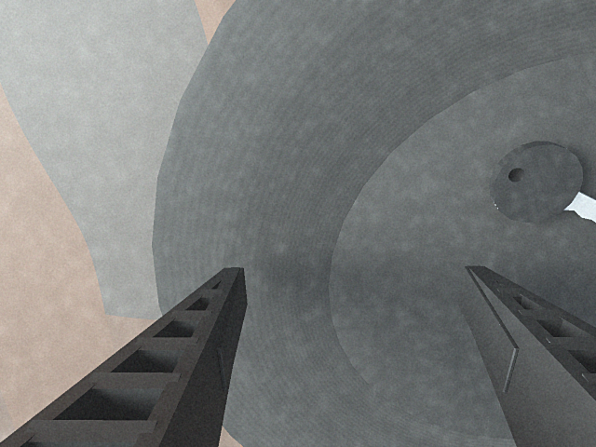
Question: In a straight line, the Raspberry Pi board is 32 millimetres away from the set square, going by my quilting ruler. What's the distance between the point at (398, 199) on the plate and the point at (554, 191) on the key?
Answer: Roughly 41 millimetres.

